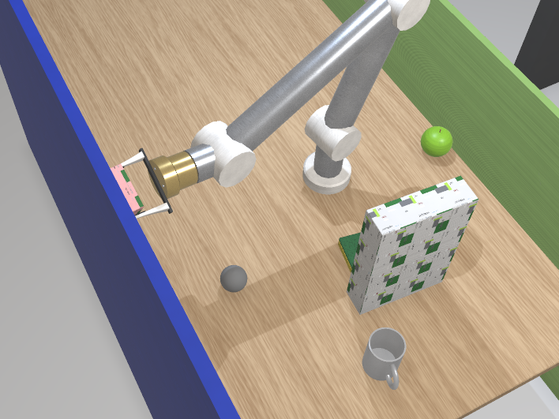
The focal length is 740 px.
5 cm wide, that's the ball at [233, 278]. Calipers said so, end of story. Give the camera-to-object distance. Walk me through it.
True size ≈ 5.0 cm (your figure)
Edge pixels: (220, 278), (246, 278)
Apparent size = 246 - 220 = 26 px
Depth = focal length * true size / apparent size = 740 * 5.0 / 26 = 142.3 cm
